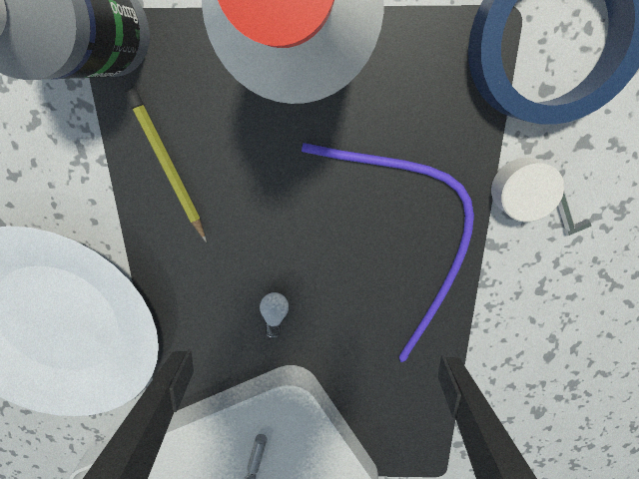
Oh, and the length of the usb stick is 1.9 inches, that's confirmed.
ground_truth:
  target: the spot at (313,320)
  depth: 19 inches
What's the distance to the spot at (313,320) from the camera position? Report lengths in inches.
I'll go with the given 19 inches.

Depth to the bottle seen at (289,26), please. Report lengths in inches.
That's 5.5 inches.

